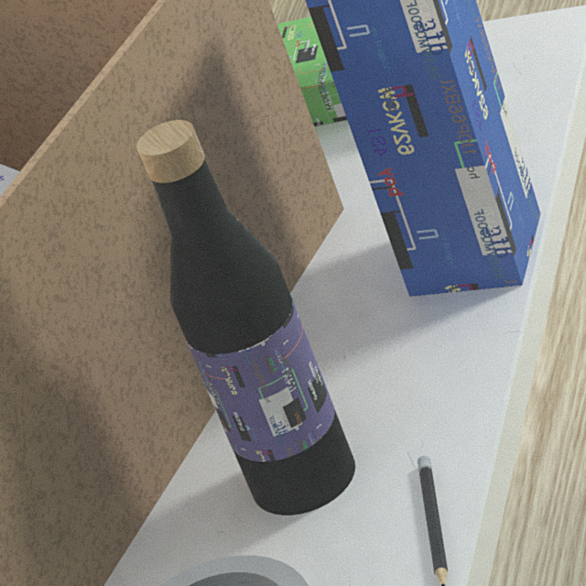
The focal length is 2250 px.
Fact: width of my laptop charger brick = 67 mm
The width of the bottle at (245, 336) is 59 mm.
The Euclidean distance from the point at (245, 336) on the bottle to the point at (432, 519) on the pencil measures 138 mm.
